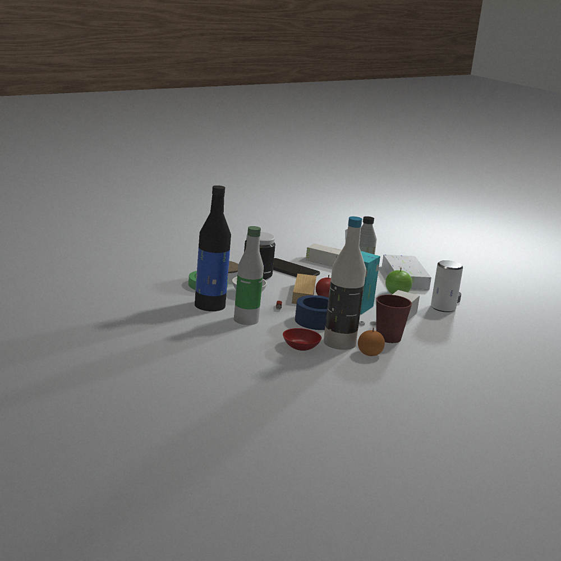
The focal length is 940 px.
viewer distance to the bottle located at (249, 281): 2.19m
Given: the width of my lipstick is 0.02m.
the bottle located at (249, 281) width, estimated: 0.06m
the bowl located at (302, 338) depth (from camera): 2.17m
